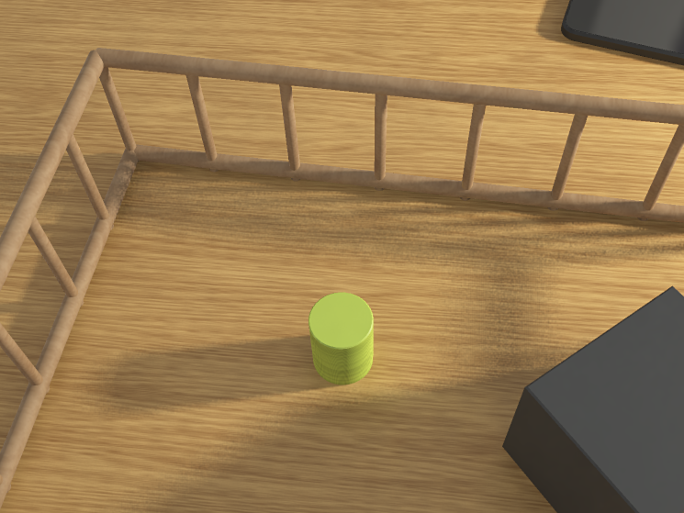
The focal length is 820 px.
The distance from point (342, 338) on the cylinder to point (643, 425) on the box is 130 mm.
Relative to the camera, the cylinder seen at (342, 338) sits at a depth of 364 mm.
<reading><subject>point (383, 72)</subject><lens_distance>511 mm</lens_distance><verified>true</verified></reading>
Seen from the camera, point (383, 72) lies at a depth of 511 mm.
